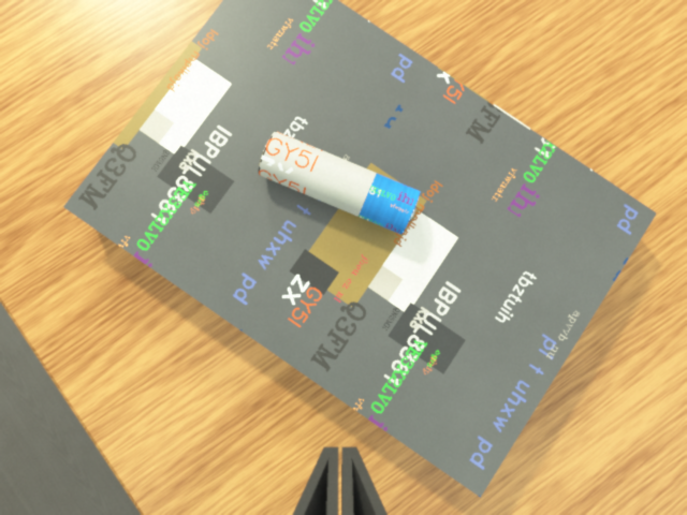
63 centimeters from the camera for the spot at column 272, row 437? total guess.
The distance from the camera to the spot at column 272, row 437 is 29 centimeters.
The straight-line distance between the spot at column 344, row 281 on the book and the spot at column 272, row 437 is 9 centimeters.
